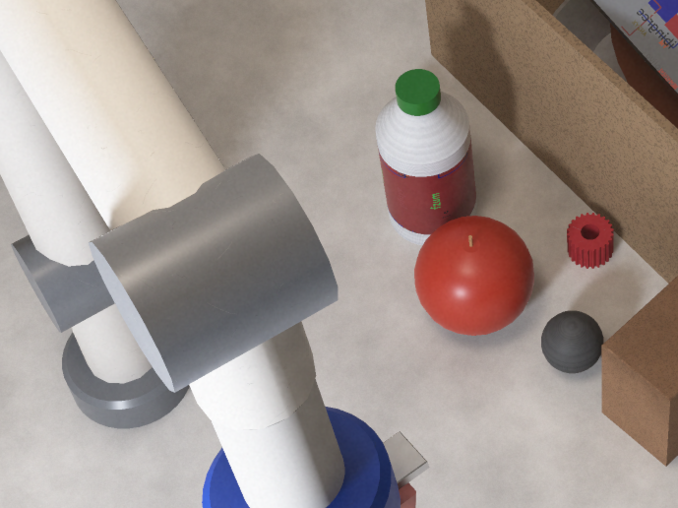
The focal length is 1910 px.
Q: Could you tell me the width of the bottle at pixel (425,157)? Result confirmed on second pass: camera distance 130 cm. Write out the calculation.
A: Depth ≈ 130.0 cm (your figure)
Edge pixels: (380, 162), (471, 149)
Apparent size = √((471 - 380)² + (162 - 149)²) = 92 px
Real size = depth × apparent size / focal length = 130.0 × 92 / 1910 = 6.3 cm
